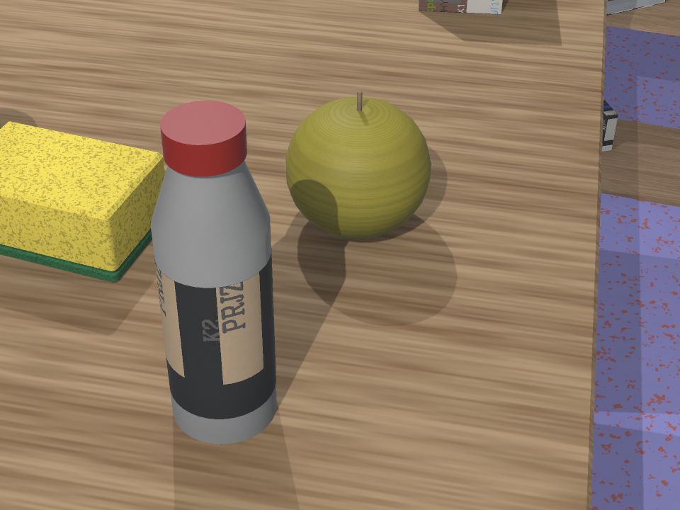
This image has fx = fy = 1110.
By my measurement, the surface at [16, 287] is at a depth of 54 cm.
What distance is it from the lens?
It's 54 cm.
